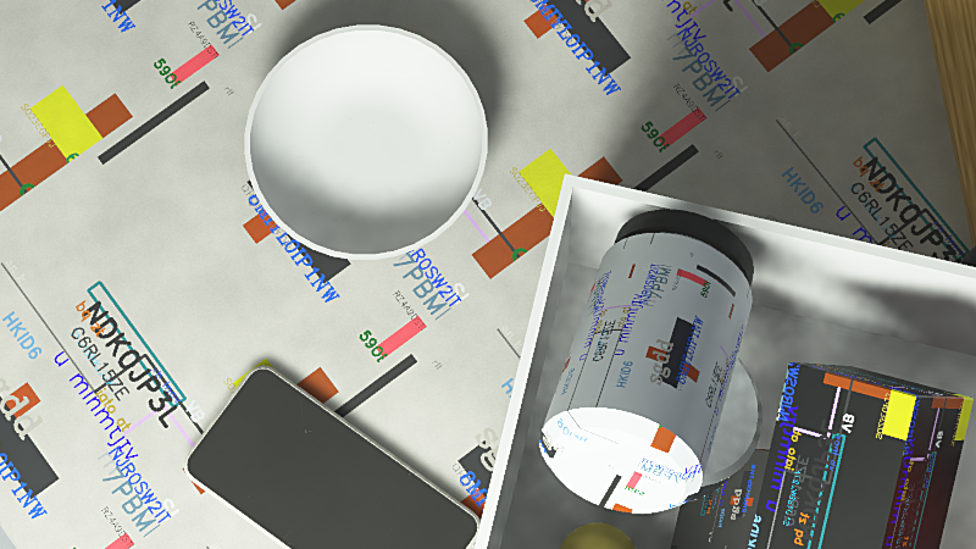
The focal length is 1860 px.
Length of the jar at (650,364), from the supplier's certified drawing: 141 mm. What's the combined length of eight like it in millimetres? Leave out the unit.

1128

